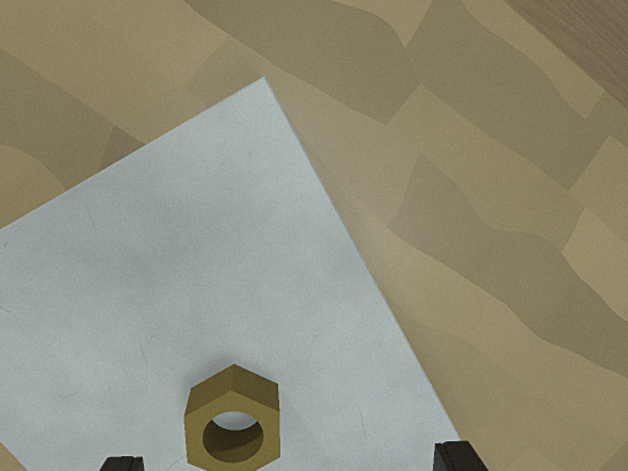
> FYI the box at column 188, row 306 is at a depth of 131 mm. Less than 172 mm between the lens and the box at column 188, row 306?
yes
